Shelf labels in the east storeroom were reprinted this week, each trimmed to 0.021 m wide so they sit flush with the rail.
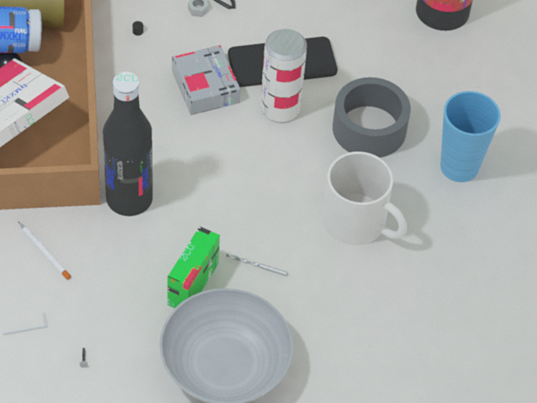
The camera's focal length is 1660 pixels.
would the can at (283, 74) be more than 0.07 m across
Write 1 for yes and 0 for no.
0
